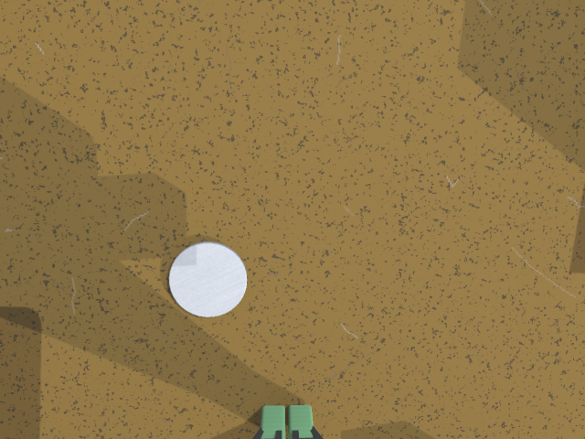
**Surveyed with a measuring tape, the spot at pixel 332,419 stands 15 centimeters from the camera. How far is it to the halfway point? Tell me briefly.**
Going by the figure you gave, it's 7.5 centimeters.

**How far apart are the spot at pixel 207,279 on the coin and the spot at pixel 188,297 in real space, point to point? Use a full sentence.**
In the real scene, the spot at pixel 207,279 on the coin and the spot at pixel 188,297 are separated by 0.7 centimeters, point to point.

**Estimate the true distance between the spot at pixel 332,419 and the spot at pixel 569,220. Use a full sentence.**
The vector from the spot at pixel 332,419 to the spot at pixel 569,220 has a length of 8.4 centimeters.

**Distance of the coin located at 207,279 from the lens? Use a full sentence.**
In camera coordinates, the coin located at 207,279 has a depth of 13.8 centimeters.

